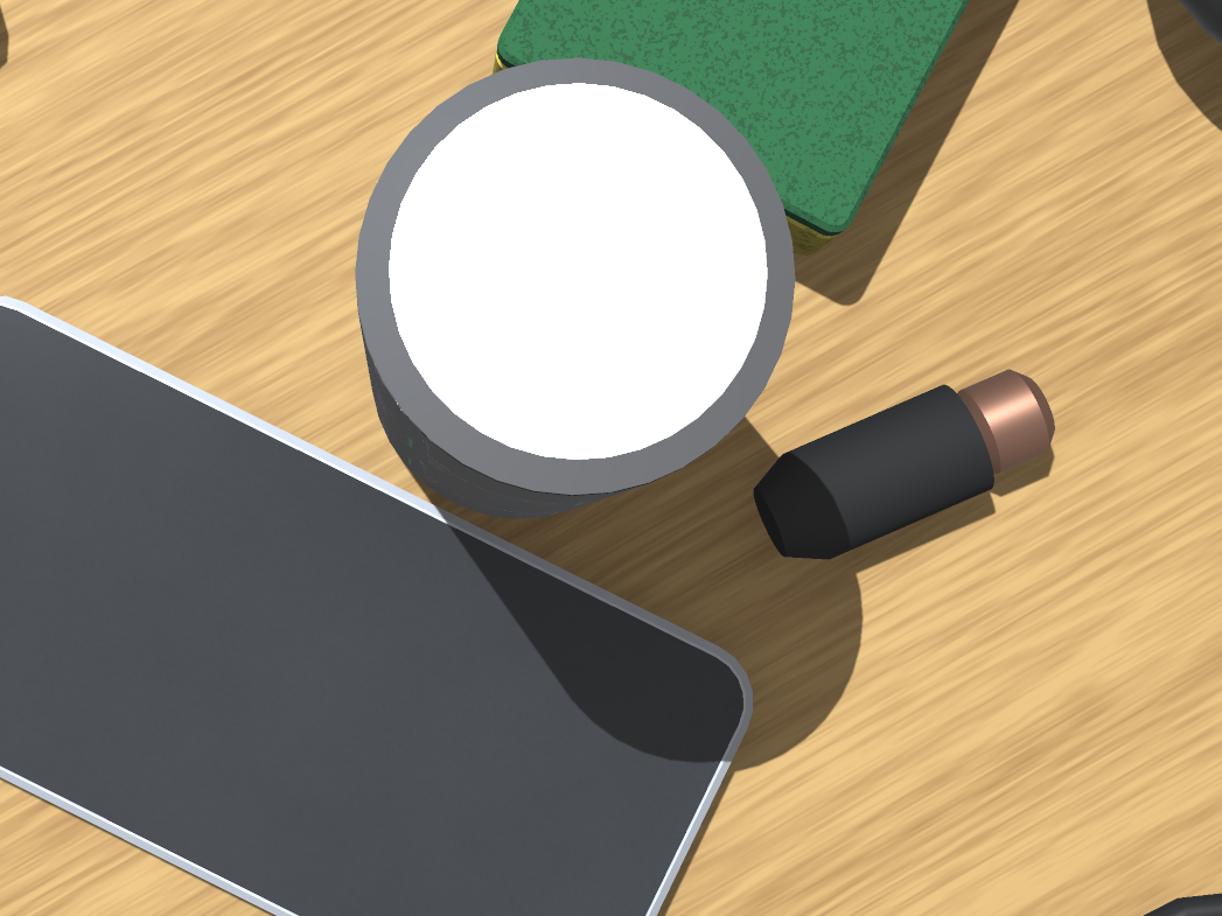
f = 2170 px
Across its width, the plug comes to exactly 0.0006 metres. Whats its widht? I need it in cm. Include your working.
0.0006 metres can't be right, so I'll go by the picture.
Depth ≈ 37.5 cm
Opposite edges: (883, 411), (928, 516)
Apparent size = √((928 − 883)² + (516 − 411)²) = 114 px
True size = depth × apparent size / focal length = 37.5 × 114 / 2170 = 2.0 cm
